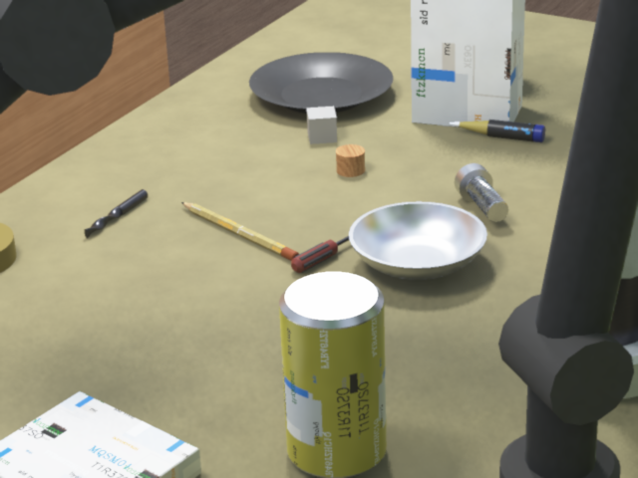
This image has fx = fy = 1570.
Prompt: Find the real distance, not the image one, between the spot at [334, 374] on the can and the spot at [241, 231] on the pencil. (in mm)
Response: ~351 mm

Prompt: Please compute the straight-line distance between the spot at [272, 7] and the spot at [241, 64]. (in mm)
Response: ~2638 mm

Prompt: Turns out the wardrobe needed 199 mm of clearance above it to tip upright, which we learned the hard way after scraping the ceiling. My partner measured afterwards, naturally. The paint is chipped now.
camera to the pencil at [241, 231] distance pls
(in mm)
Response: ~1305 mm

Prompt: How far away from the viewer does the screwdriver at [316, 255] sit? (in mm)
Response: ~1257 mm

